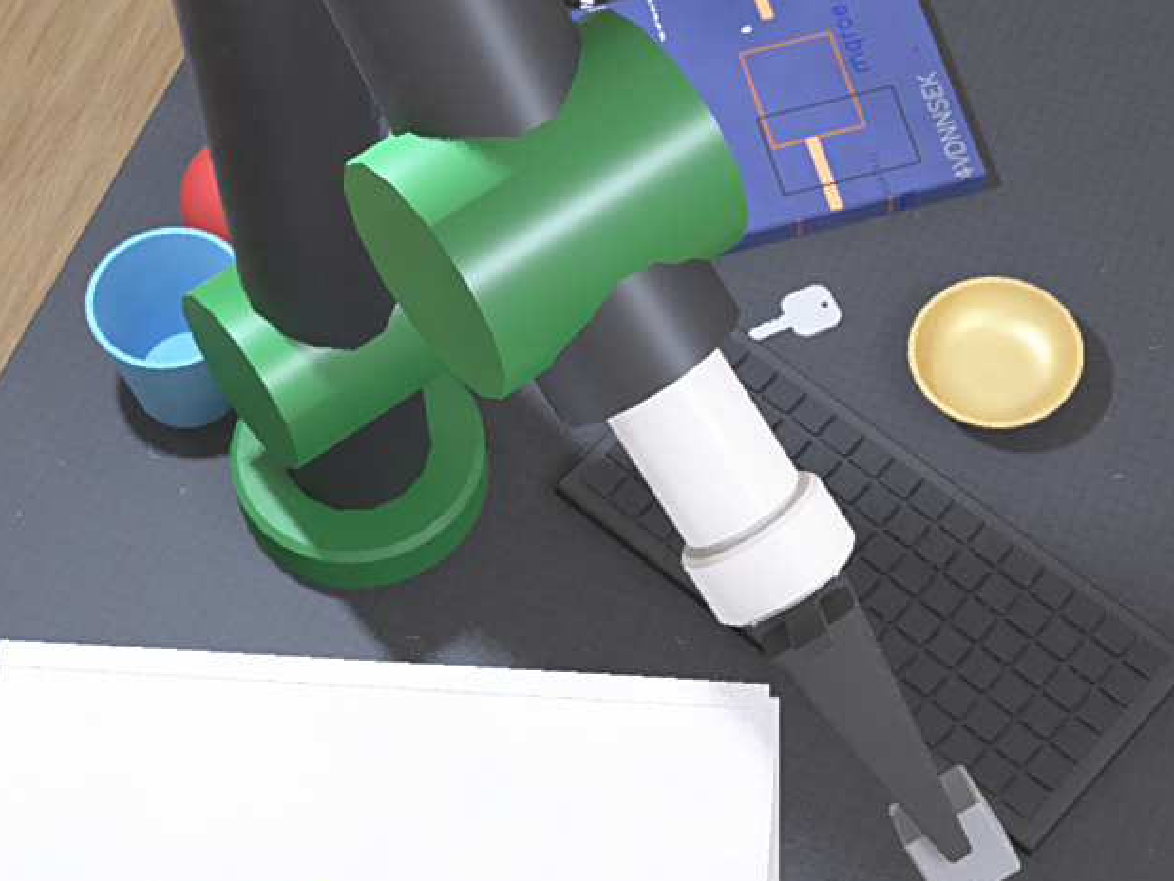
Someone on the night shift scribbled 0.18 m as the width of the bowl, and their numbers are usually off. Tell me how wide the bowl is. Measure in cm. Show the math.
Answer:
Distance ≈ 181.8 cm
Edges: (908, 353), (1081, 353)
Size in the image = 1081 - 908 = 173 px
Focal length ≈ 3580 px
Actual size = distance * size in the image / focal length = 181.8 * 173 / 3580 = 8.8 cm
